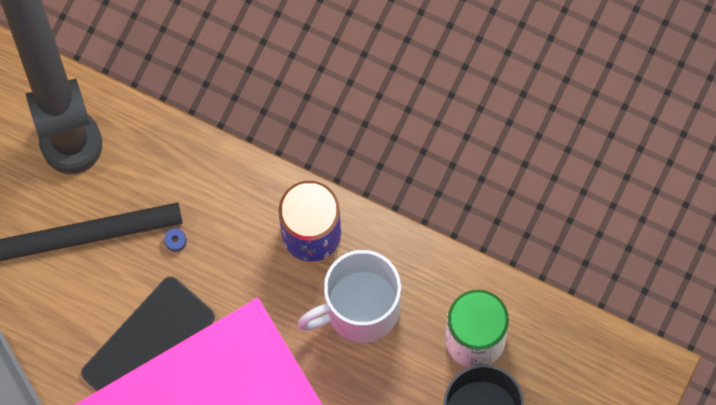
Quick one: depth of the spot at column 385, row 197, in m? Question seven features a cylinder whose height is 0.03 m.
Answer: It's 4.56 m away.
